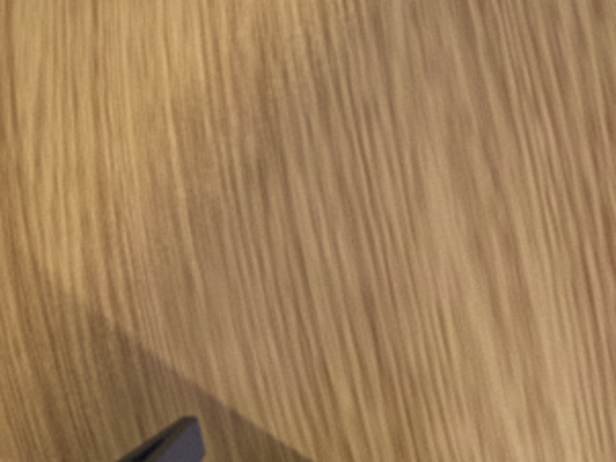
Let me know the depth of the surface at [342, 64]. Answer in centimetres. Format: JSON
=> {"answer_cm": 20.4}
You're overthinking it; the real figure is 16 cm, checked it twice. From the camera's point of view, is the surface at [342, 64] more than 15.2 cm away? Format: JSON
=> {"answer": true}
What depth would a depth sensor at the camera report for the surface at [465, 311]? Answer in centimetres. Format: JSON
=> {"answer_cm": 14.9}
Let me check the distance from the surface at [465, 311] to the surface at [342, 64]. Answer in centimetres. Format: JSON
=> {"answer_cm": 7.2}
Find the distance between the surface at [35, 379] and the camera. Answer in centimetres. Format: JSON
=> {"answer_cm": 19.7}
